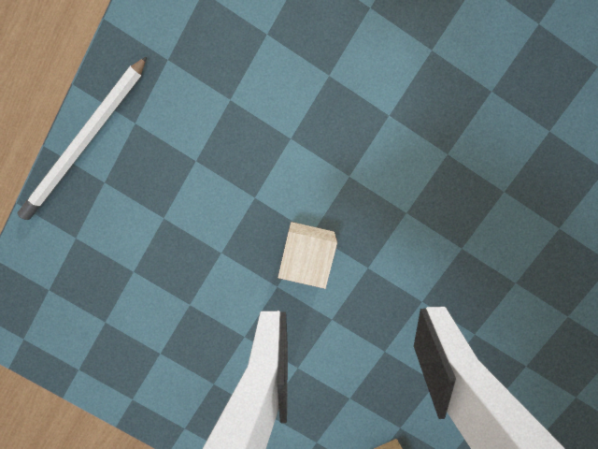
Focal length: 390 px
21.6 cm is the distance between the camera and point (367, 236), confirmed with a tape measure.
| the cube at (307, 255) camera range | 19.4 cm |
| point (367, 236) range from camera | 21.6 cm |
